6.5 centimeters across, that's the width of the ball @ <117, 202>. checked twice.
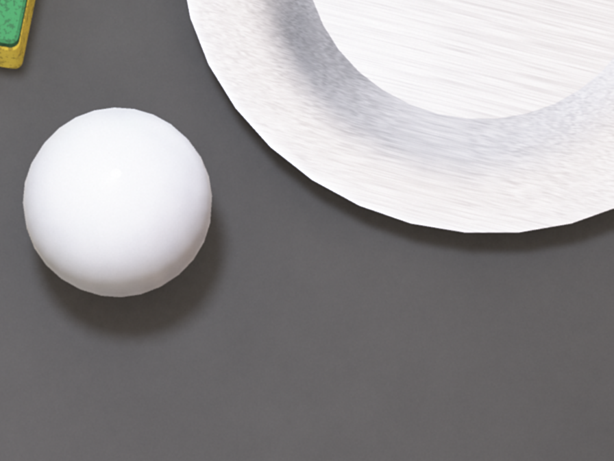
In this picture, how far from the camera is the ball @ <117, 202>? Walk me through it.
Real size ≈ 6.5 cm (your figure)
Opposite edges: (51, 137), (184, 269)
Size in pixels = √((184 − 51)² + (269 − 137)²) = 187 px
Focal length ≈ 2450 px
Distance = focal length × real size / size in pixels = 2450 × 6.5 / 187 = 85.2 cm
